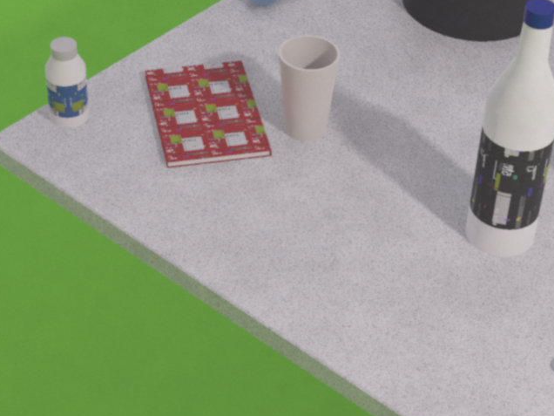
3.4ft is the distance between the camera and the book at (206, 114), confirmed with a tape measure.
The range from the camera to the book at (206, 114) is 3.4ft.
